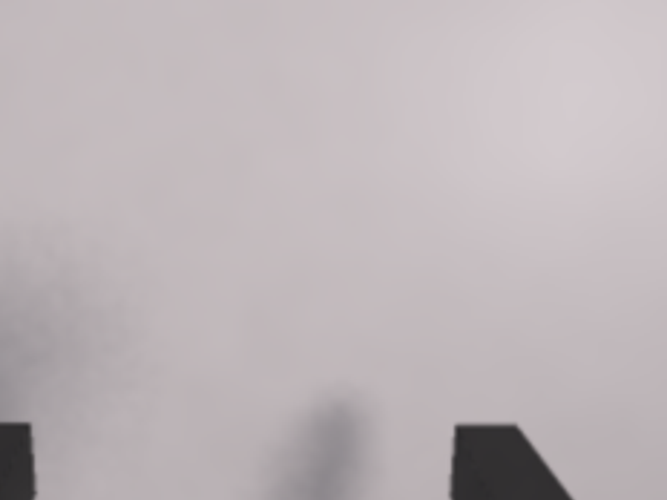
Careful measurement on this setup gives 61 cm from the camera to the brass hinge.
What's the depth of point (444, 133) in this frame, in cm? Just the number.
20
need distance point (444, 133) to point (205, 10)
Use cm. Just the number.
6
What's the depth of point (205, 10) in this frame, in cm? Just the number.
20
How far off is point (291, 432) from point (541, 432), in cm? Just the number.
6
